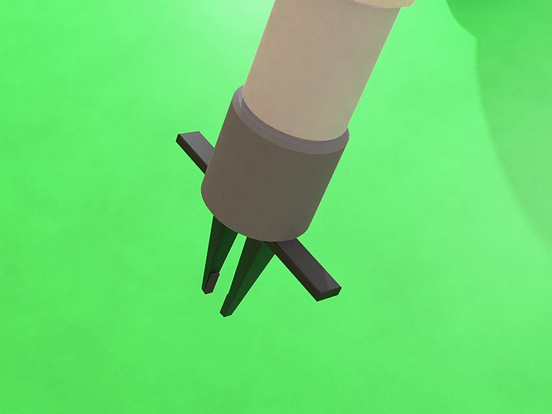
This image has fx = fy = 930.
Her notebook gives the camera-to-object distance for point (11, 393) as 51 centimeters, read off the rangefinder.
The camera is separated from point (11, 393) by 51 centimeters.
